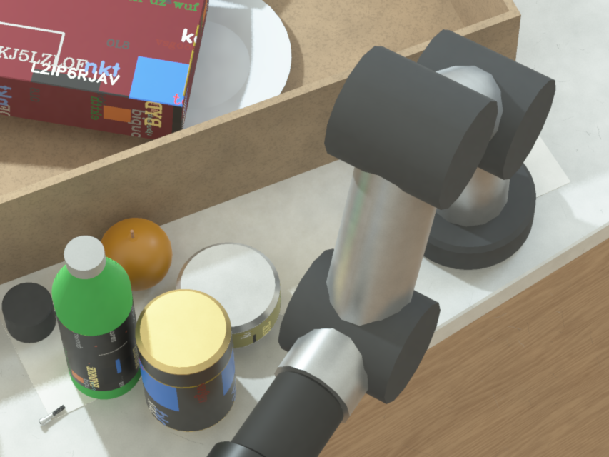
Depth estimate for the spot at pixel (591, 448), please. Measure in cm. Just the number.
257
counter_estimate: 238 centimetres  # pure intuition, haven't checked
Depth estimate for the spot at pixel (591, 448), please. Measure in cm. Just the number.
257
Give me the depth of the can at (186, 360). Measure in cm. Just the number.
172
